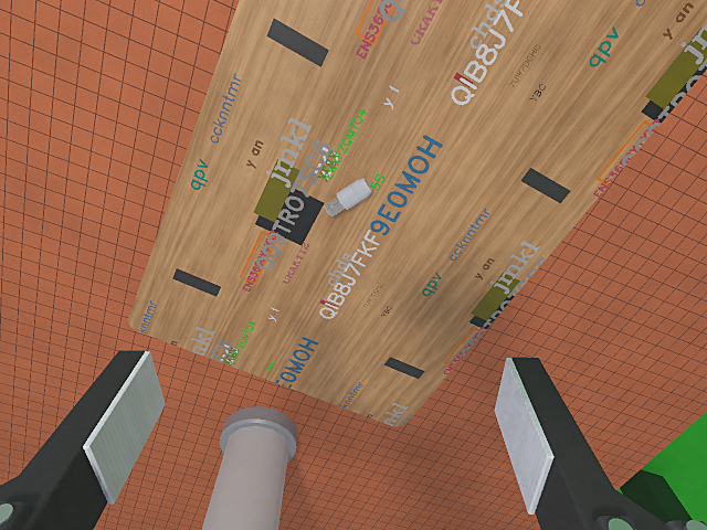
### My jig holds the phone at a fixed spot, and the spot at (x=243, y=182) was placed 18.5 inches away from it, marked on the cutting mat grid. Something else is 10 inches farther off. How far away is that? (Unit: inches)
28.5

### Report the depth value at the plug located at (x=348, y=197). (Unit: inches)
18.1

